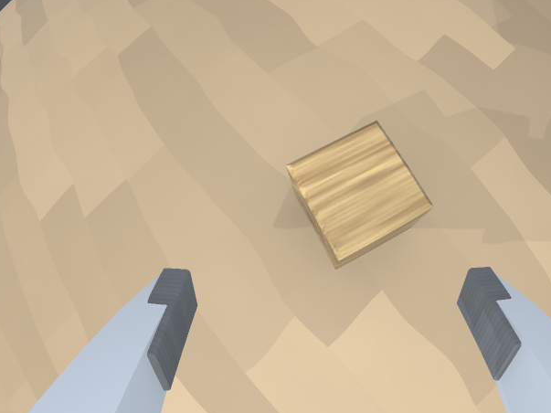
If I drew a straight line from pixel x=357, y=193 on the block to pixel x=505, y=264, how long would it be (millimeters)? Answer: 71 millimetres.
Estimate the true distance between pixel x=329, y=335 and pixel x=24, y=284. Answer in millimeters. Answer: 148 millimetres.
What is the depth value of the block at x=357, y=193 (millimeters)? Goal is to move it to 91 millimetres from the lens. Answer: 89 millimetres.
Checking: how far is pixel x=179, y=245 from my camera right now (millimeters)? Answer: 126 millimetres.
